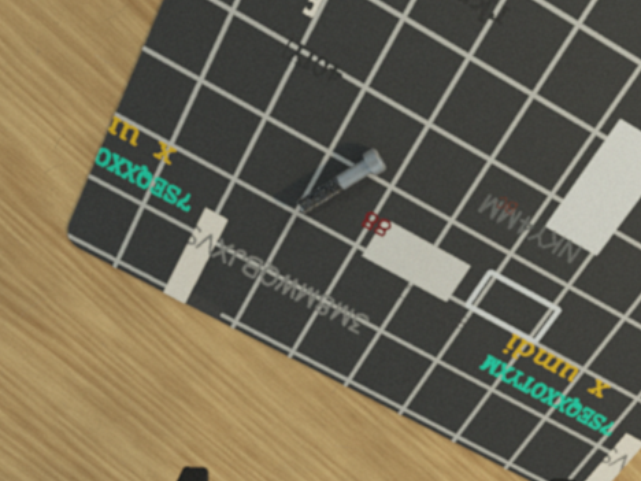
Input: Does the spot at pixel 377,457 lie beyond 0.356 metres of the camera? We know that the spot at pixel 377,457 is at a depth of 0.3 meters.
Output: no
